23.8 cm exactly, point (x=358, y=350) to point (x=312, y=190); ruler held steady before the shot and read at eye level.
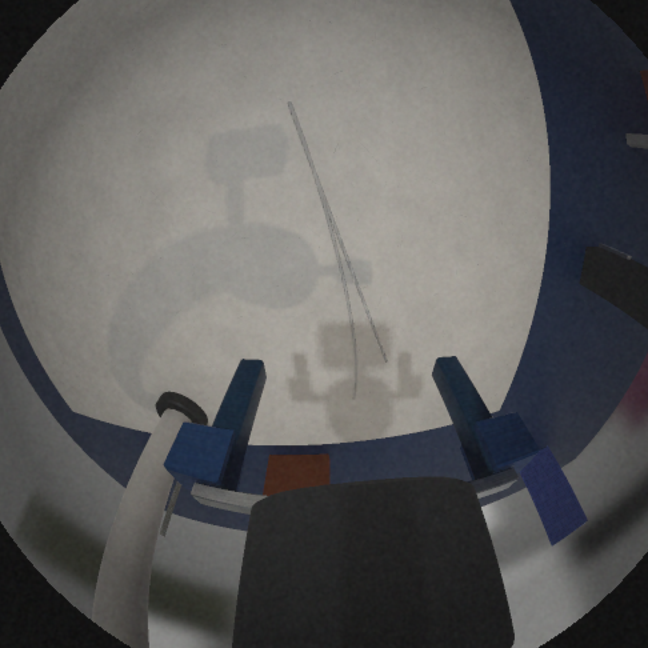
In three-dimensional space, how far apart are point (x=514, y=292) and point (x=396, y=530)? 41.5 cm
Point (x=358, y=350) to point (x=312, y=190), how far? 23.8 cm
